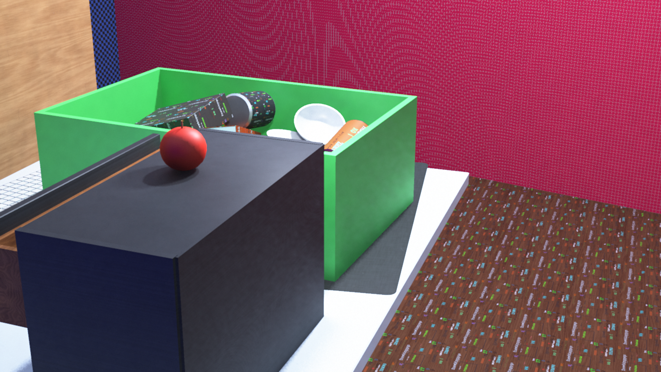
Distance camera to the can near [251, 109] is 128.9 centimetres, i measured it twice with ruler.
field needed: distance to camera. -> That's given as 128.9 centimetres.
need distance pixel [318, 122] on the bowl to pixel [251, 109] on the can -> It comes to 9.9 centimetres.
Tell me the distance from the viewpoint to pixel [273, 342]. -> It's 88.8 centimetres away.
